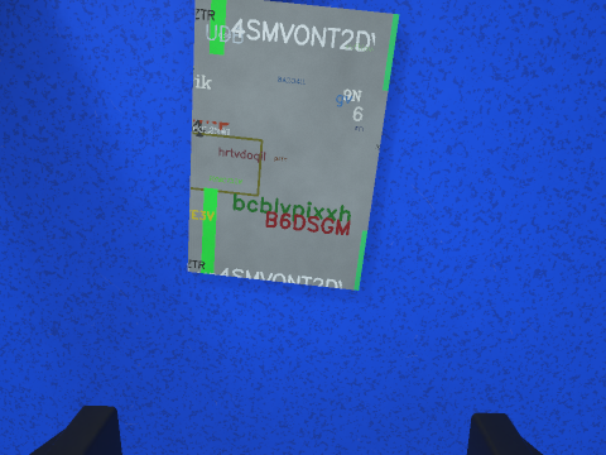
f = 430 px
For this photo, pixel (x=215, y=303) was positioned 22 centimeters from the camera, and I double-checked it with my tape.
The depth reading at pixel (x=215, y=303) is 22 centimeters.
